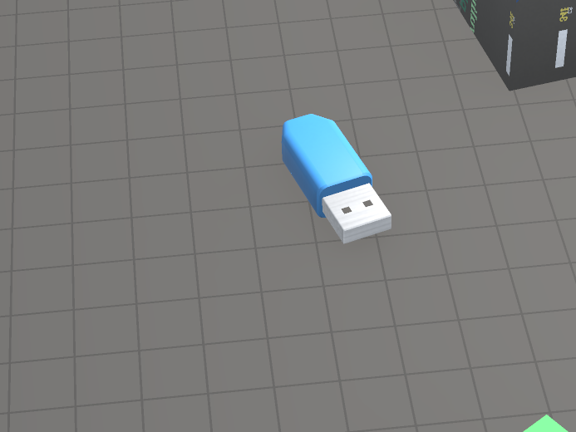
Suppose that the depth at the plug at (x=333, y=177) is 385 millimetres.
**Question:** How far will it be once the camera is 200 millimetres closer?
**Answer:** 185 millimetres.

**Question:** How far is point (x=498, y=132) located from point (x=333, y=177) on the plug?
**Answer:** ~49 millimetres.

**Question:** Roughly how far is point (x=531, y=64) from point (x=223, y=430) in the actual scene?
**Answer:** ~130 millimetres.

